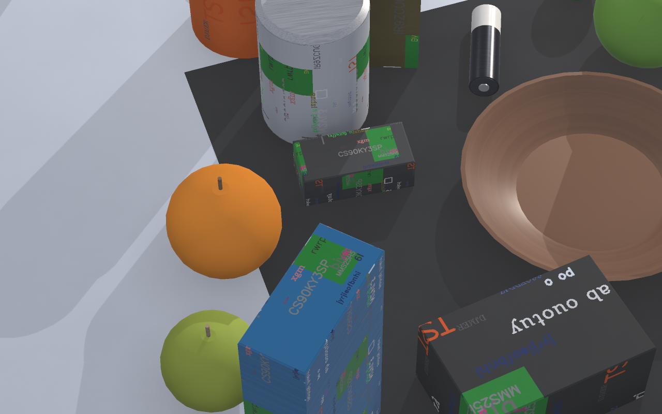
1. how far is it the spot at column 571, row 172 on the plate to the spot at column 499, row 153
50 mm or so.
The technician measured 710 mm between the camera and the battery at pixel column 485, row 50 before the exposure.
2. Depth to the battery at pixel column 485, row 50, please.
710 mm from the camera.
